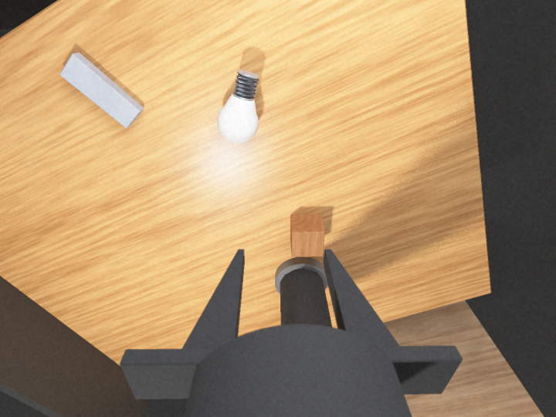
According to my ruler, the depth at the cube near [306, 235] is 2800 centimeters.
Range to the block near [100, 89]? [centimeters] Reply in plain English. Looks like 33.7 centimeters.
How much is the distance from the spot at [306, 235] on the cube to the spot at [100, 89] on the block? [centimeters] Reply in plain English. approx 30.5 centimeters
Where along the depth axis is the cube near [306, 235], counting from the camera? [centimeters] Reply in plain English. It looks closer to 41.5 centimeters, so I'd double-check that 2800 centimeters.
